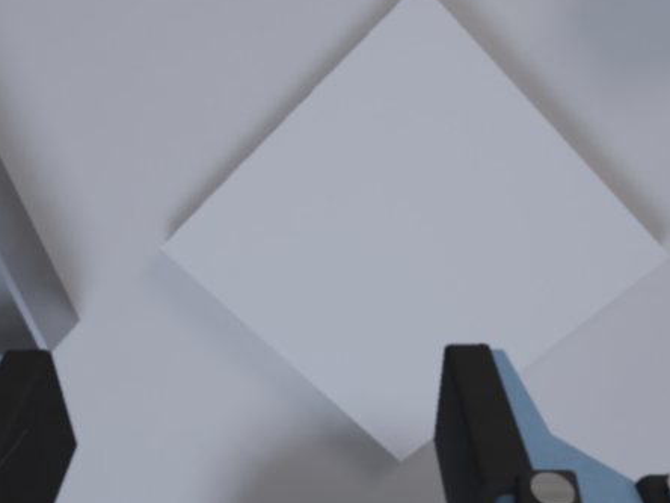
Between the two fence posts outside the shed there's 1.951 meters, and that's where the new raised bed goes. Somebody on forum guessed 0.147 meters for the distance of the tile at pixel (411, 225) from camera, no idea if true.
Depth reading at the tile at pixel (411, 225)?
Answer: 0.172 meters
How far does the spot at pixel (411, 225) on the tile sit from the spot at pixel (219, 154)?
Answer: 0.054 meters
